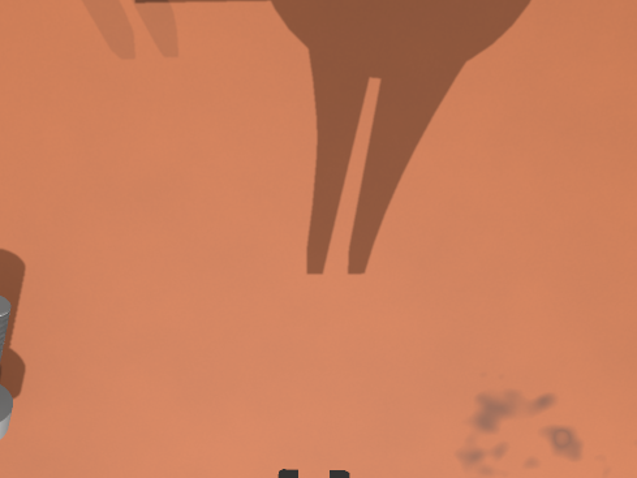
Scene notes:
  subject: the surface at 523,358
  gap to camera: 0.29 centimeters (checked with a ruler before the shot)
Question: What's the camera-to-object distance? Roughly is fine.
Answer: I think there's been a mix-up: it looks like 21 centimeters, not 0.29 centimeters.

